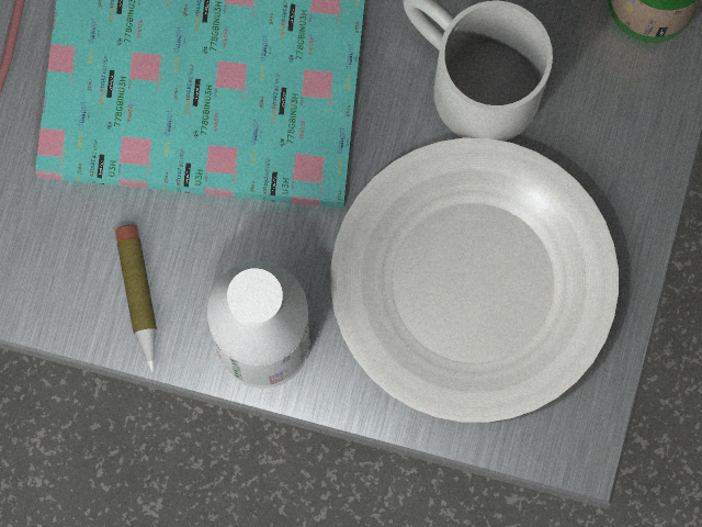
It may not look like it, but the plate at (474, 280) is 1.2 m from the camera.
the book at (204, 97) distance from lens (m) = 1.2
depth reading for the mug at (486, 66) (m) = 1.2
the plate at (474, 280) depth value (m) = 1.2
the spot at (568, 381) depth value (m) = 1.2
